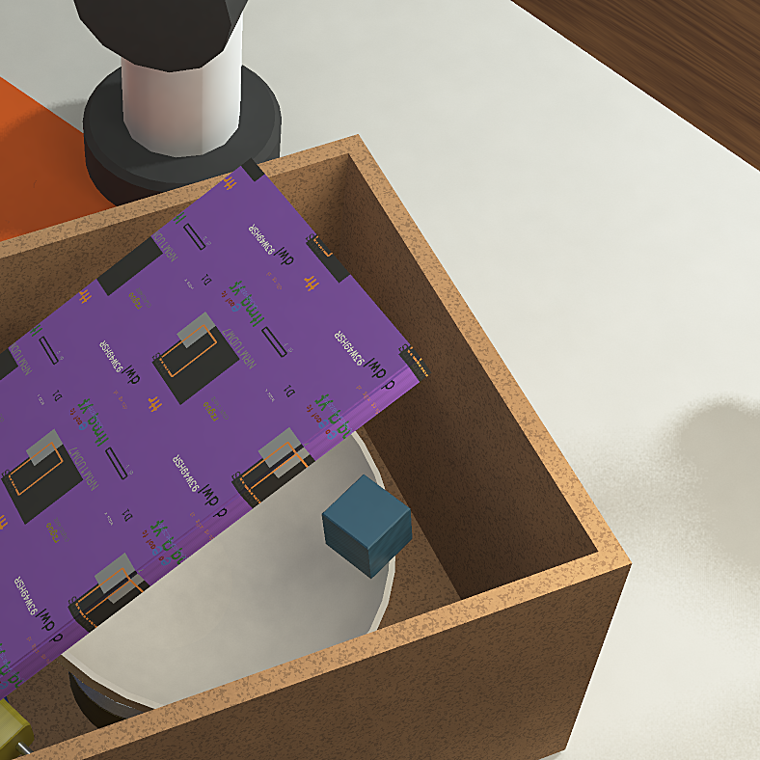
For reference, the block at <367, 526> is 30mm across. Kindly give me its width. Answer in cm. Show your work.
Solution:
Physical span = 3.0 cm (as stated)
No estimate is needed, so the answer is 3.0 cm.
